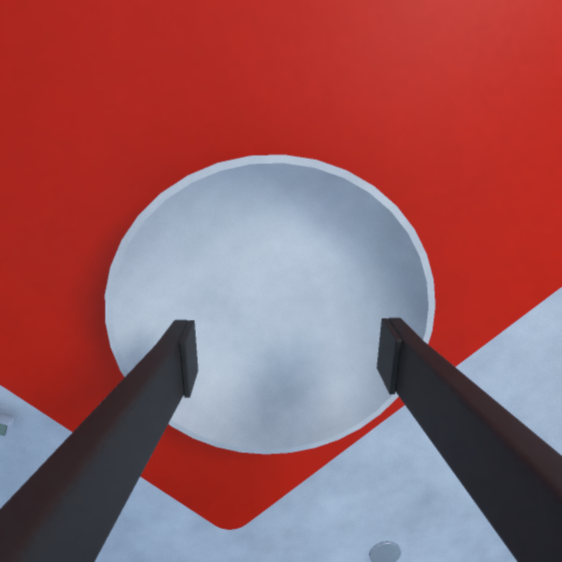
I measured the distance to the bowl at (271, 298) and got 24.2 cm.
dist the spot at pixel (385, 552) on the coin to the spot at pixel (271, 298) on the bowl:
26.1 cm
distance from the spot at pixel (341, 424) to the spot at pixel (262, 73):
20.9 cm
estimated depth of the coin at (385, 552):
33.4 cm
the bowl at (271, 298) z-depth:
24.2 cm
